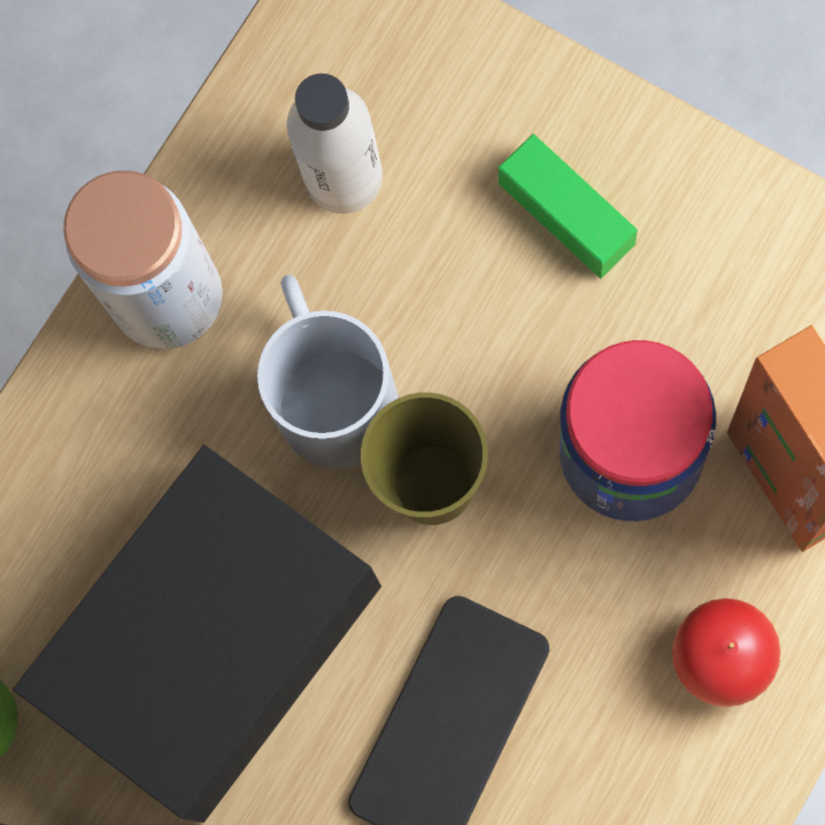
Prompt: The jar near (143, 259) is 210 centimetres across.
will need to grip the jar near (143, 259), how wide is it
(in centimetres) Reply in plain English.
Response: Roughly 6.7 centimetres. The 210 centimetres figure must have the wrong number or unit.

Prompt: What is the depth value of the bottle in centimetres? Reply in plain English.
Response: Approximately 125.5 centimetres.

